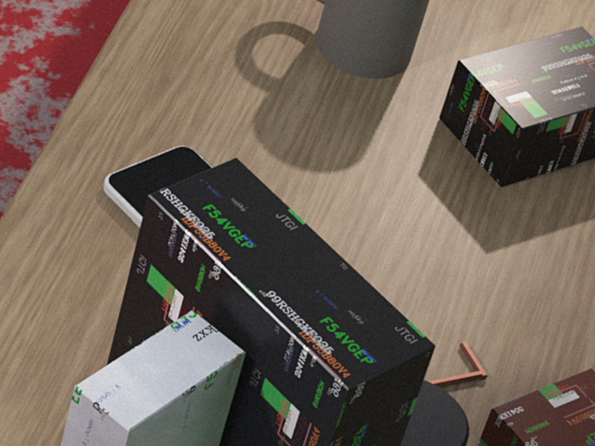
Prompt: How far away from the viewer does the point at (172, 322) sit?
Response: 4.8 ft

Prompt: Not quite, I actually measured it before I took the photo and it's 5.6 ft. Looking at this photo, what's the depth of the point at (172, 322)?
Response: 5.6 ft

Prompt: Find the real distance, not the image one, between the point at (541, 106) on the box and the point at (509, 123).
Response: 0.1 ft

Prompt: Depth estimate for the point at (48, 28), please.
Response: 11.4 ft

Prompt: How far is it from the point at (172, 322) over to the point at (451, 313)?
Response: 1.2 ft

